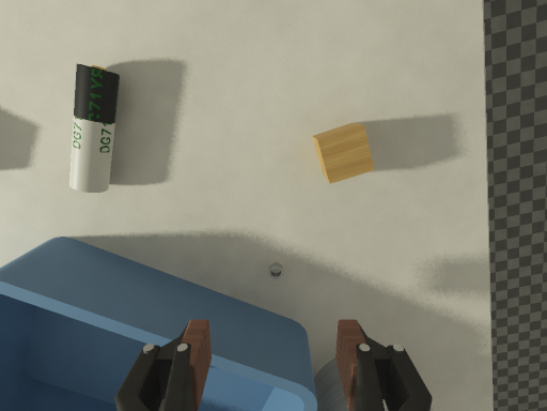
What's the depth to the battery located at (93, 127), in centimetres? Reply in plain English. Around 16.9cm.
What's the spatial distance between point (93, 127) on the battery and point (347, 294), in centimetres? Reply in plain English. approx 19.8cm
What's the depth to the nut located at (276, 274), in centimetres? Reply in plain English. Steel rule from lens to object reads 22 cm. 22cm from the camera.
